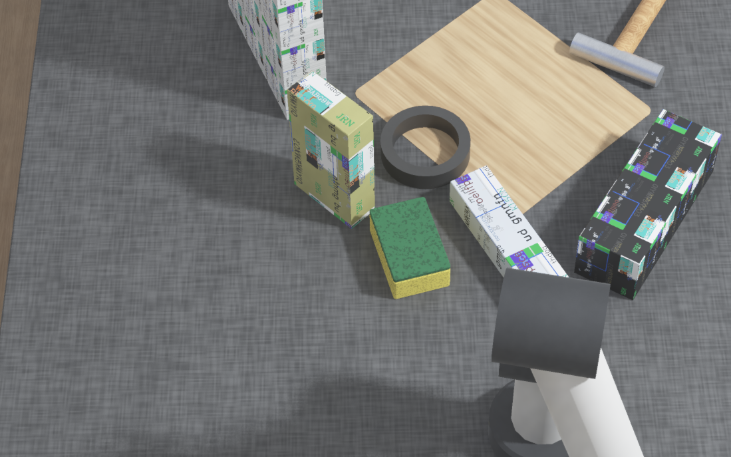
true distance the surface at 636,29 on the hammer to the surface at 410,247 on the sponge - 42 cm.
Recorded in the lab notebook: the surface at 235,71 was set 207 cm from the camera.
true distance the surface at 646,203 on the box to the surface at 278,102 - 44 cm.
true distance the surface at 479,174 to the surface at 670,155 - 20 cm.
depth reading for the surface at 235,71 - 207 cm.
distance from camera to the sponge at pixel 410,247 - 188 cm.
